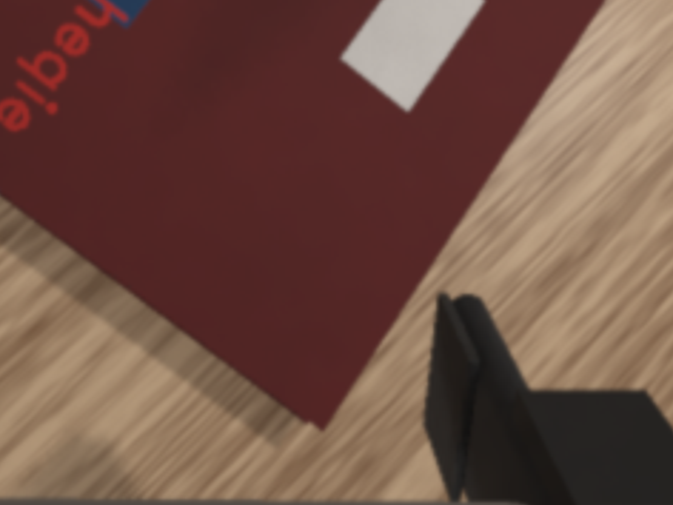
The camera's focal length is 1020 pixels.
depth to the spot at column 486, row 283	24 centimetres
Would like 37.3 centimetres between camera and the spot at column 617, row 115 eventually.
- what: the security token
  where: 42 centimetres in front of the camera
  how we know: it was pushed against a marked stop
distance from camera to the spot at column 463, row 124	22.7 centimetres
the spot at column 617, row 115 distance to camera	25.3 centimetres
